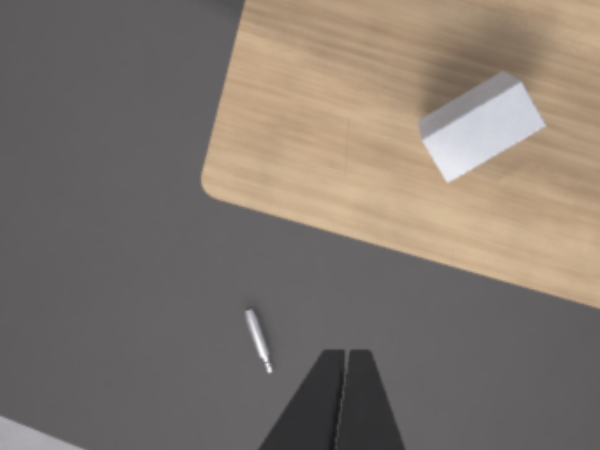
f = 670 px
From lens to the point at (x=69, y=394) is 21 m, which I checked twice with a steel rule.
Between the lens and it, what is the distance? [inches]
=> About 20.6 inches, going by the photo. Is 21 m a typo?
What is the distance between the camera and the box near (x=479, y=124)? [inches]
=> 14.2 inches
